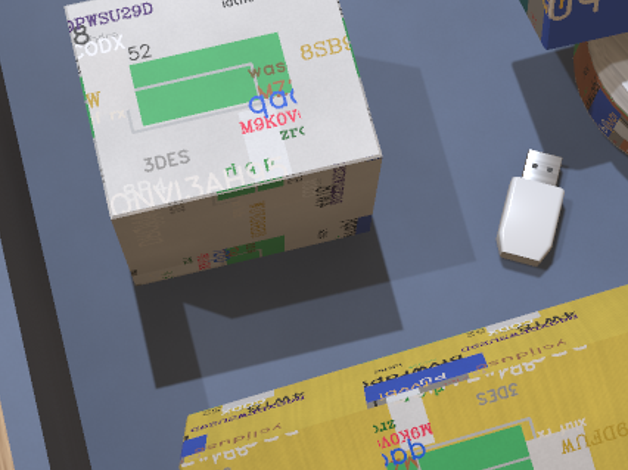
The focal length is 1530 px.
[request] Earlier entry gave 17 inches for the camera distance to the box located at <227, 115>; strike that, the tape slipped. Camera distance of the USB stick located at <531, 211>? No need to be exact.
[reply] about 21 inches
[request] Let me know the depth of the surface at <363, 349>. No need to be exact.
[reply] about 21 inches
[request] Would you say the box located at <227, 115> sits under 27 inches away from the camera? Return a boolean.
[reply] true
